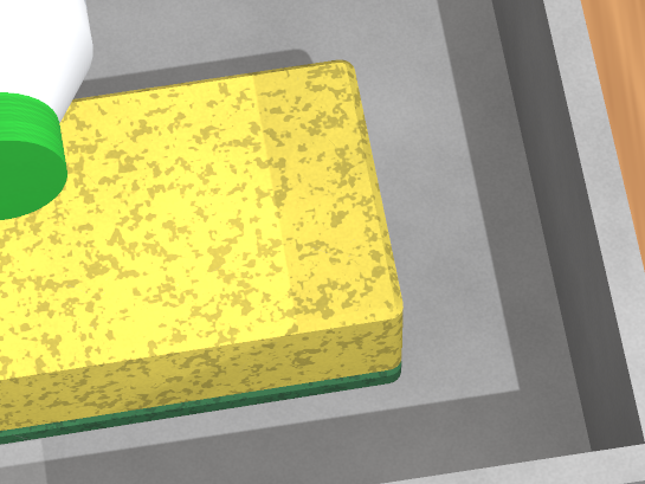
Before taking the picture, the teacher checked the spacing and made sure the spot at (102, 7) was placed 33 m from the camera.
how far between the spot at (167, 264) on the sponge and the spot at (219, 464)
roughly 1.9 inches
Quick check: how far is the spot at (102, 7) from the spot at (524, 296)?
roughly 5 inches
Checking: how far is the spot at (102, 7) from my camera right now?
That 33 m doesn't fit this picture. I'd estimate 32.6 inches.
